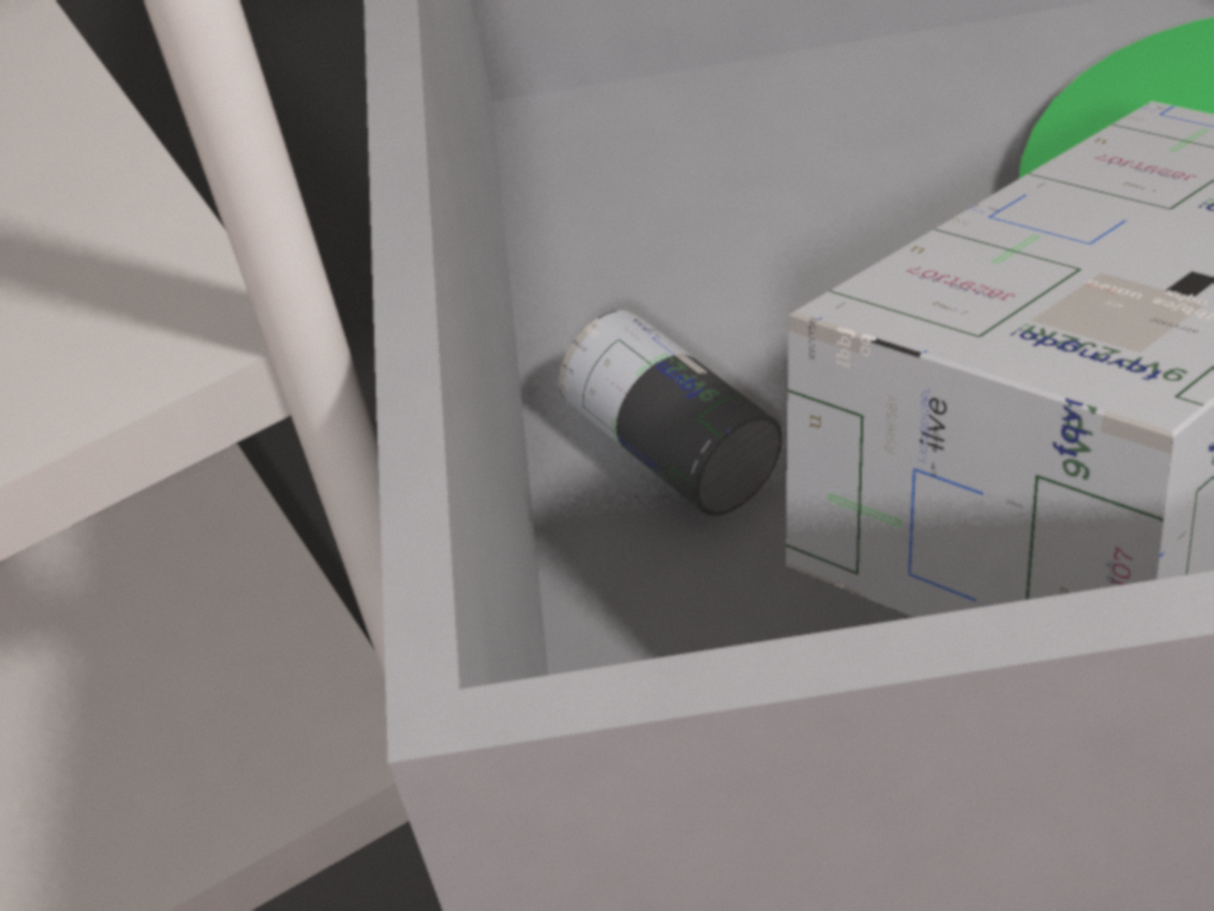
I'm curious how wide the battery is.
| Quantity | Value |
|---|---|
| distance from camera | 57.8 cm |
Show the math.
Depth = 57.8 cm, as given
Edges: (634, 454), (705, 367)
Span in the image = √((705 − 634)² + (454 − 367)²) = 112 px
Focal length ≈ 2050 px
Physical span = depth × span in the image ÷ focal length = 57.8 × 112 ÷ 2050 = 3.2 cm
